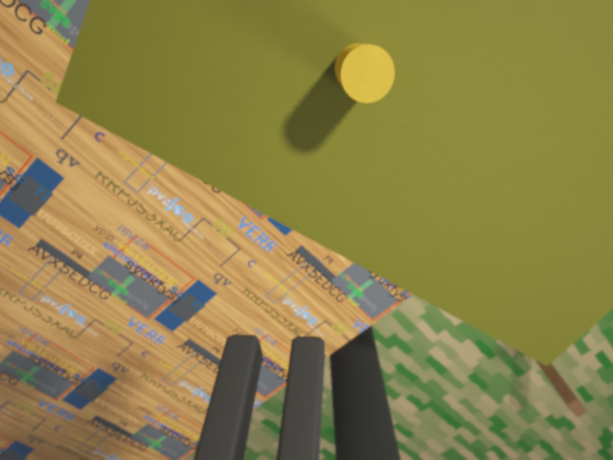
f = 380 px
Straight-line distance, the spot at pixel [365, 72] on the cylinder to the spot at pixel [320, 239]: 15.6 cm.
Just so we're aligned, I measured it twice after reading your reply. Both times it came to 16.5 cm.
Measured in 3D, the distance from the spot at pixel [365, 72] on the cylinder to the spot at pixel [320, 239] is 16.5 cm.
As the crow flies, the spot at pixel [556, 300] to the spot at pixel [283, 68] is 36.2 cm.
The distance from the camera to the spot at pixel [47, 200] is 34.5 cm.
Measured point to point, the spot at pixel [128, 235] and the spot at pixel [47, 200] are 6.8 cm apart.
